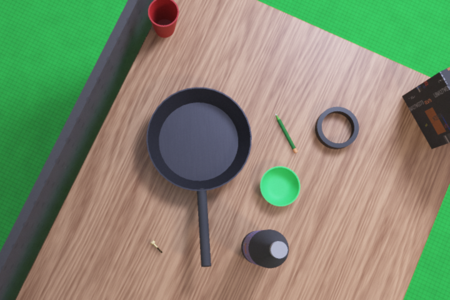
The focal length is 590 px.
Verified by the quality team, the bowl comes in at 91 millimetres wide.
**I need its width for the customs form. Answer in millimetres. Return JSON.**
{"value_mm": 91}

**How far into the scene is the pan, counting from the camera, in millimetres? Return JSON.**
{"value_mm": 1383}

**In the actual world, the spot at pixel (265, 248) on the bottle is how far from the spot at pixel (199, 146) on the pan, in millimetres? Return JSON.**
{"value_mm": 348}

